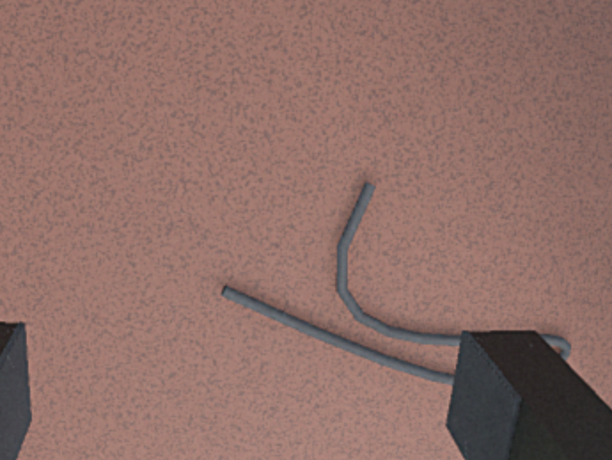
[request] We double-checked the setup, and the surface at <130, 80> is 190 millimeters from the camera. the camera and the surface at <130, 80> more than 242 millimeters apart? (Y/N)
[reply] N
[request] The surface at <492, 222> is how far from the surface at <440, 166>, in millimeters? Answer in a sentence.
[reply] It comes to 24 millimeters.
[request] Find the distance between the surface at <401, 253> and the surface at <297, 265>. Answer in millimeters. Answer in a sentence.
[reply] It comes to 30 millimeters.
